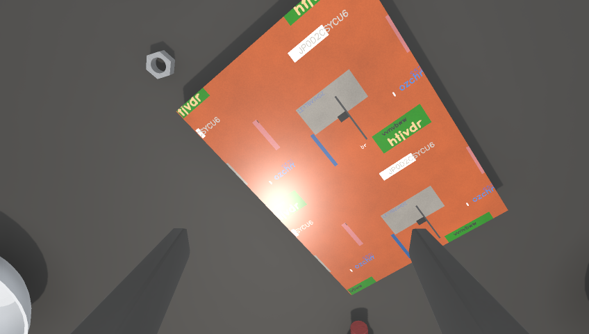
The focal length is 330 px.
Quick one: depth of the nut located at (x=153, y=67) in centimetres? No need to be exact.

23 cm

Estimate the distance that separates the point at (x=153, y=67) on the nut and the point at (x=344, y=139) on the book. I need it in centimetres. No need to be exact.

14 cm

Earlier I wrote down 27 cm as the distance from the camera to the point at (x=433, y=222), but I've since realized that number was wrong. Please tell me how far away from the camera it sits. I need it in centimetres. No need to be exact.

26 cm

